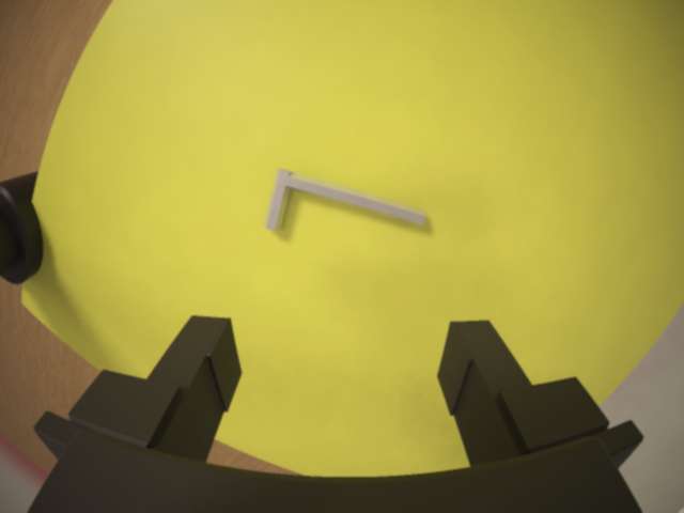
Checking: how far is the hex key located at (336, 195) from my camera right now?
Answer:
6.4 inches.
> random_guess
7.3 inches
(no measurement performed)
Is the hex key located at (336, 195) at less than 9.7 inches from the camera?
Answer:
Yes.
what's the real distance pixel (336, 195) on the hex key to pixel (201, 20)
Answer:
5.2 inches.
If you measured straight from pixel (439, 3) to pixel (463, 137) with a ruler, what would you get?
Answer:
3.3 inches.
